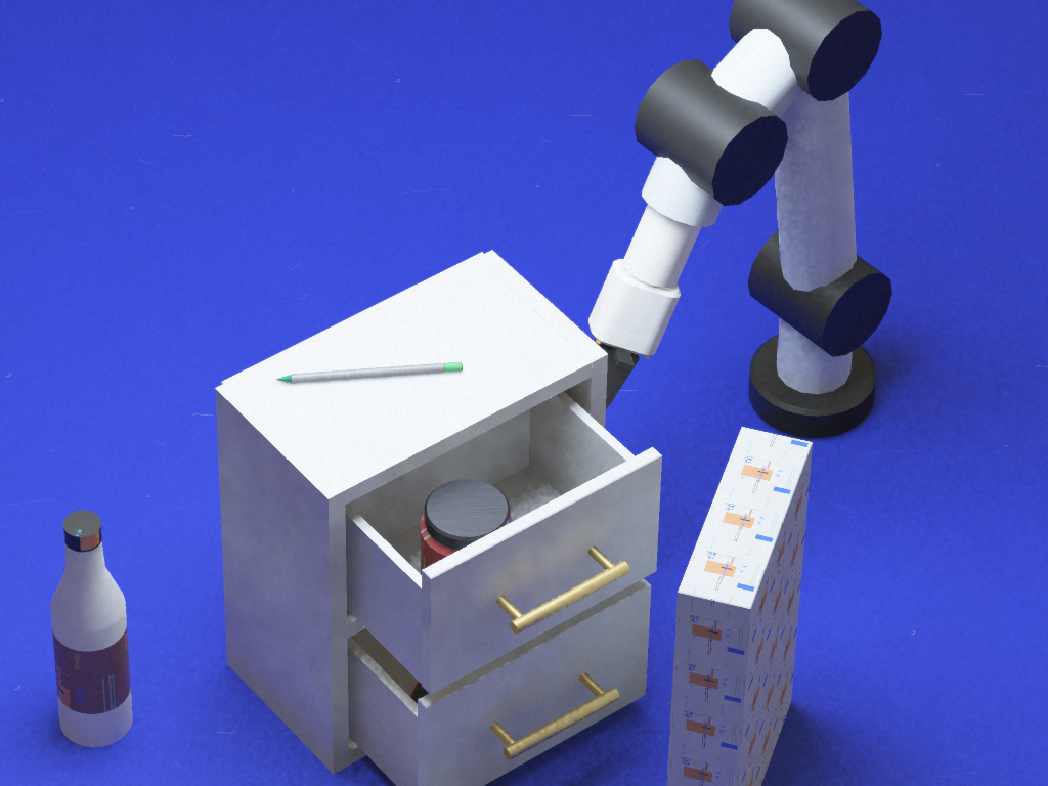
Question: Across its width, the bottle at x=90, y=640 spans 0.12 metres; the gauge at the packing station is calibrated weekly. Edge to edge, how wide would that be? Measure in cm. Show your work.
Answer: True size = 12.0 cm (from the question)
So the width is 12.0 cm.
